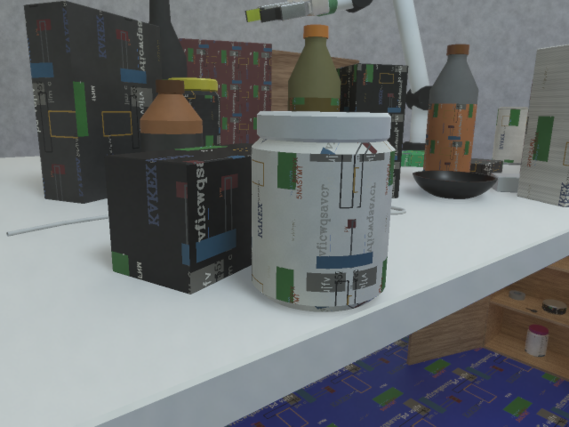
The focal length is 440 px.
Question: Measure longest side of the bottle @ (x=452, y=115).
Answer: around 17.5 cm

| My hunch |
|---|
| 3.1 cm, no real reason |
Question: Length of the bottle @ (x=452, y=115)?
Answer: Estimated 17.5 cm.

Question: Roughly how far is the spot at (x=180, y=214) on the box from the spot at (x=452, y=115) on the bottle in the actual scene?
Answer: I'd say 49.1 cm.

